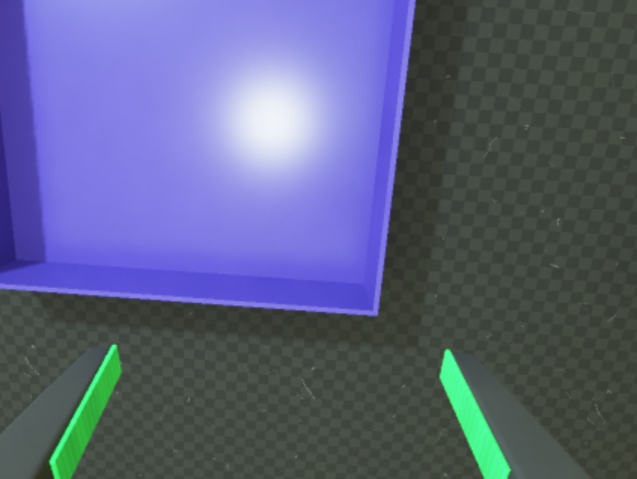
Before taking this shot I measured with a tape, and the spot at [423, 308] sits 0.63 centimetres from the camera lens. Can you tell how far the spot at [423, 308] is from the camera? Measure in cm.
Roughly 42 centimetres. The 0.63 centimetres figure must have the wrong number or unit.
